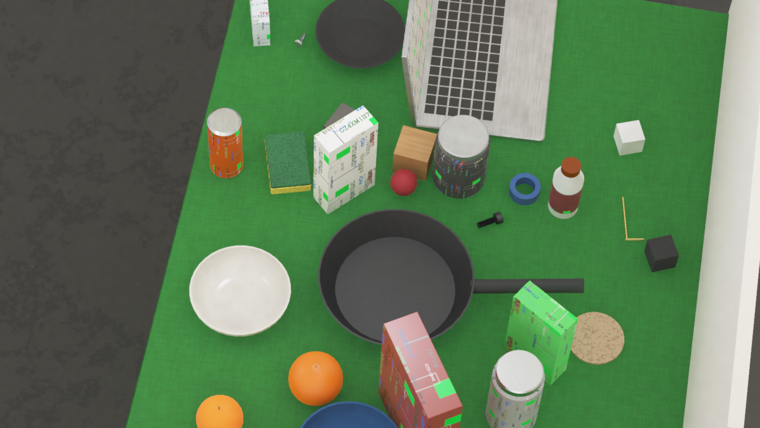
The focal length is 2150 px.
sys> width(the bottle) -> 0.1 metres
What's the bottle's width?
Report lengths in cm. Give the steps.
Physical size = 10.0 cm (given)
No estimate is needed, so the answer is 10.0 cm.
